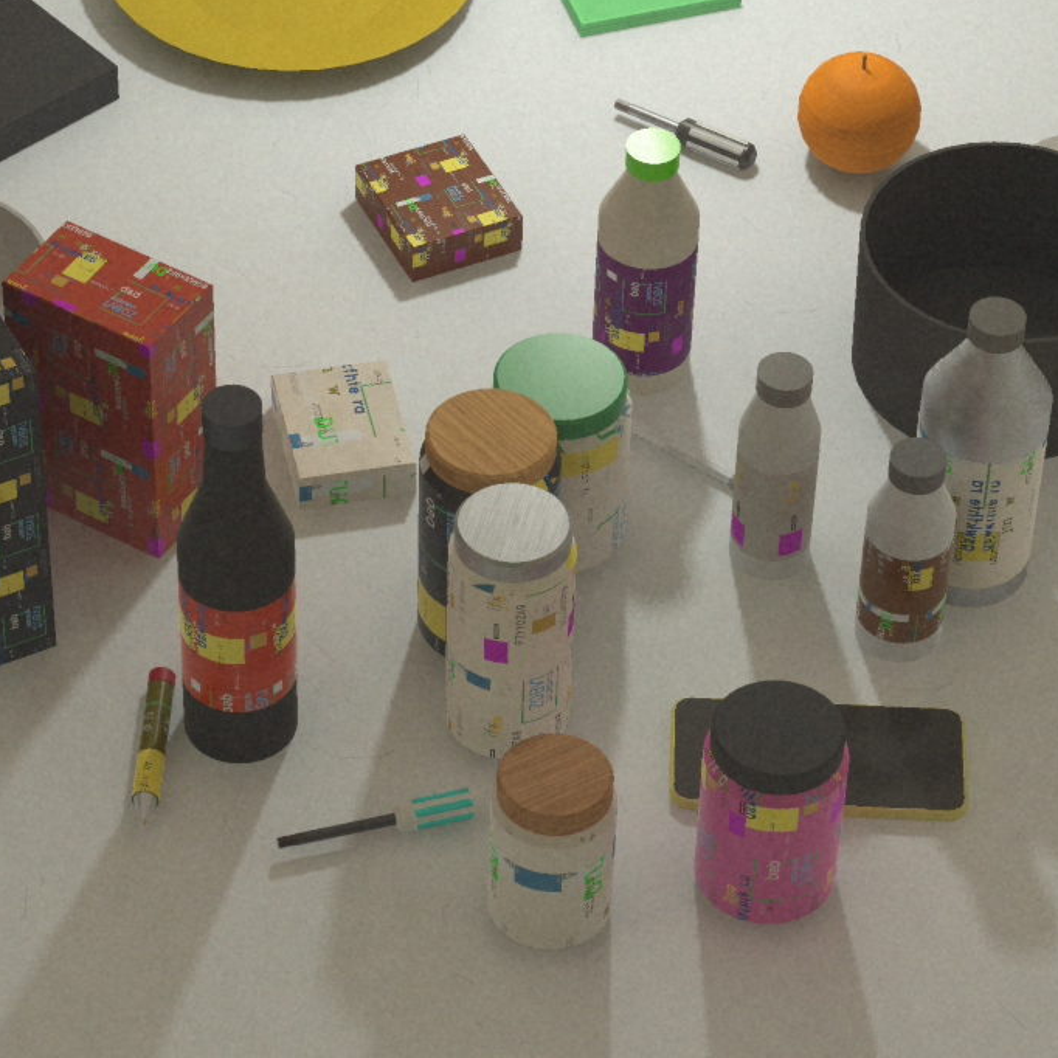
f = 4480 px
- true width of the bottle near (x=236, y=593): 0.06 meters.
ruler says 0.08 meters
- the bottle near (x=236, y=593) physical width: 0.08 meters.
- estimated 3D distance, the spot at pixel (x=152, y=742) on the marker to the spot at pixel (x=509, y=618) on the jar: 0.28 meters.
